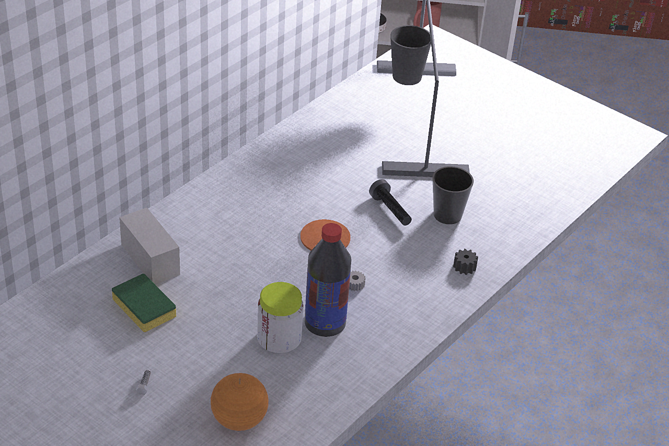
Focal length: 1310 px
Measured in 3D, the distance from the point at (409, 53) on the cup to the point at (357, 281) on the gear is 0.48 metres.
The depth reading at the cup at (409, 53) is 2.39 metres.
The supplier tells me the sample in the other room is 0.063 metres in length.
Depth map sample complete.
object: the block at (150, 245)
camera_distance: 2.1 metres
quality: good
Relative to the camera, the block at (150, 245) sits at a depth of 2.1 metres.
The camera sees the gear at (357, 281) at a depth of 2.13 metres.
